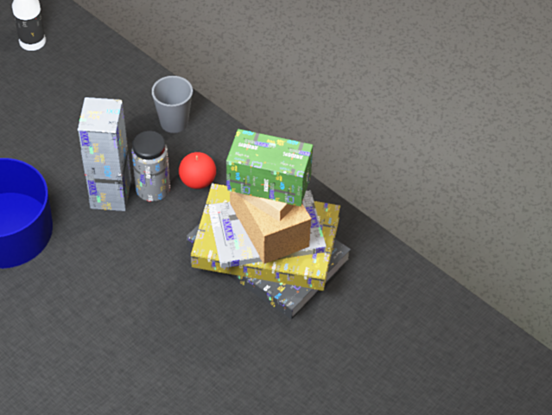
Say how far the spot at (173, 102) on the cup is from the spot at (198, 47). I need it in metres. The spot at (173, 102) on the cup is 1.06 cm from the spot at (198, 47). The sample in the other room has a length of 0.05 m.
Roughly 1.06 m. The 1.06 cm figure must have the wrong number or unit.
